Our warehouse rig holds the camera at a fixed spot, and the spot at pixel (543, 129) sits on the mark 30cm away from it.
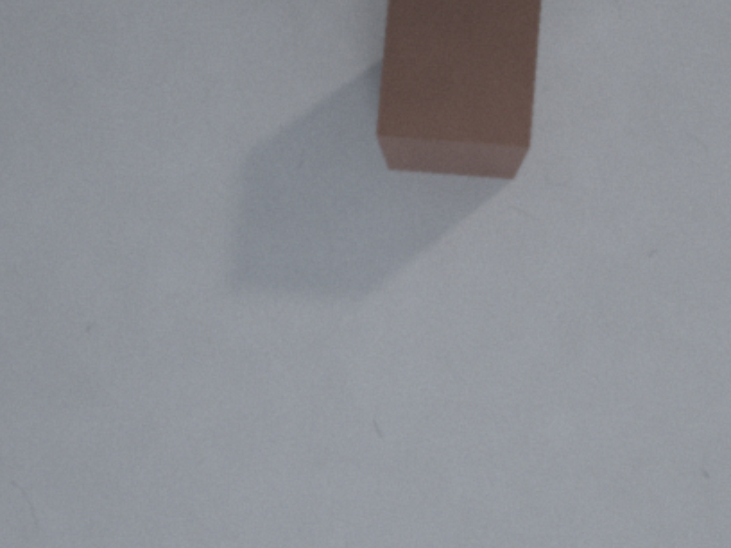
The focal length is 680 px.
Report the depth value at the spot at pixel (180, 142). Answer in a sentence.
The depth is 31.9cm.
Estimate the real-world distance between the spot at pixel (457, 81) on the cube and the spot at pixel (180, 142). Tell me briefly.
Straight line: 13.7cm.
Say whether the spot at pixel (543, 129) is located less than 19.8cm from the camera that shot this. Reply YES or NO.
NO
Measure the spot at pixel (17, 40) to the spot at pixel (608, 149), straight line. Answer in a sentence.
I get 27.6cm.
